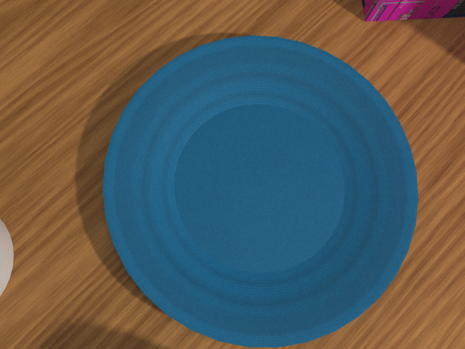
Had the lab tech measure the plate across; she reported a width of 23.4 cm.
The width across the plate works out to 23.4 cm.
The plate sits 35.5 cm from the camera.
